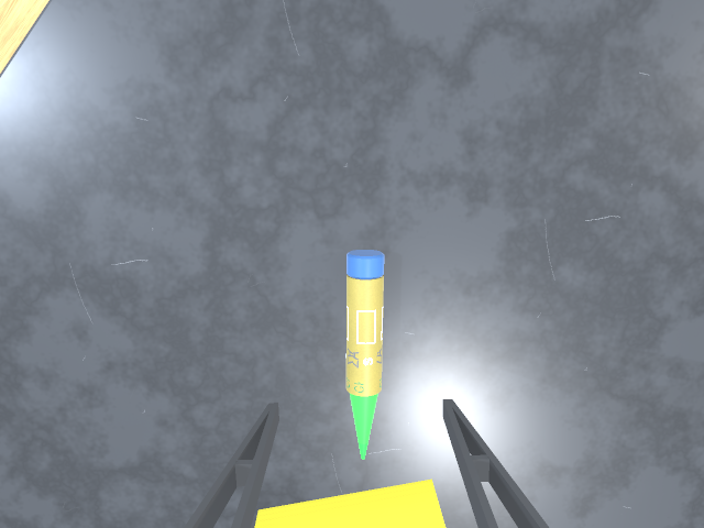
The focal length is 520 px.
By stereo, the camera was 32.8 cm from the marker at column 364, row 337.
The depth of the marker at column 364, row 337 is 32.8 cm.
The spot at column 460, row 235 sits 34 cm from the camera.
